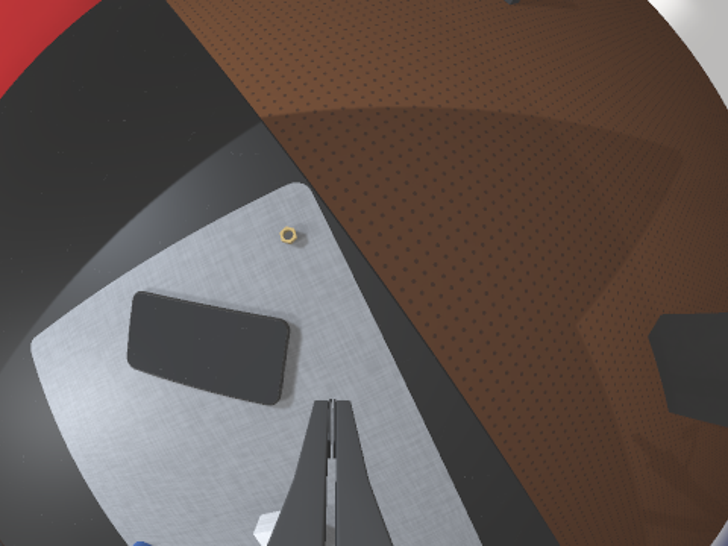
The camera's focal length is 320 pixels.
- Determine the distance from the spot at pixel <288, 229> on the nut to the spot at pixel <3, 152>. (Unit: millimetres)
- 541mm
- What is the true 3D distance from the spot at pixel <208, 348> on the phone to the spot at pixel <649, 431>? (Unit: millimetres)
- 1822mm
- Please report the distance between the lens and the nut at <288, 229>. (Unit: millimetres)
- 259mm
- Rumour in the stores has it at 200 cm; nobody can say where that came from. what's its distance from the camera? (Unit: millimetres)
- 259mm
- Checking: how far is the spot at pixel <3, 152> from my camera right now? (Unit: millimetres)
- 243mm
